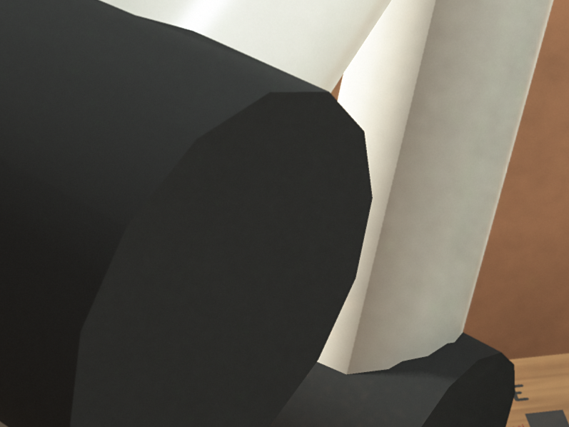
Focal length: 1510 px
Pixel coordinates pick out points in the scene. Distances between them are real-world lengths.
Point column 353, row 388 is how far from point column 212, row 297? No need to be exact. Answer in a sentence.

The distance from point column 212, row 297 to point column 353, row 388 is 33 centimetres.

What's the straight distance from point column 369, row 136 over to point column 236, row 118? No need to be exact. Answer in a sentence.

A string stretched from point column 369, row 136 to point column 236, row 118 would measure 31 centimetres.

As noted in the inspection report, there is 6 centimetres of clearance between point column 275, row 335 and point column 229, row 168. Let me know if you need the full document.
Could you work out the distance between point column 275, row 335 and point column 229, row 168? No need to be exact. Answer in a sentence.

From point column 275, row 335 to point column 229, row 168 it is 6 centimetres.

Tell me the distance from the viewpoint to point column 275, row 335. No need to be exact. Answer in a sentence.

In camera coordinates, point column 275, row 335 has a depth of 36 centimetres.

